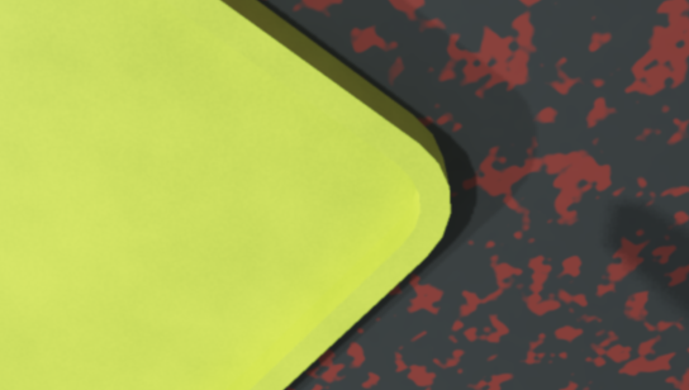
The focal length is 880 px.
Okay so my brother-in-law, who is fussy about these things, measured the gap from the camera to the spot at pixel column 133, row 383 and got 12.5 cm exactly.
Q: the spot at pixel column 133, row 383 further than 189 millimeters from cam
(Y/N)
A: N
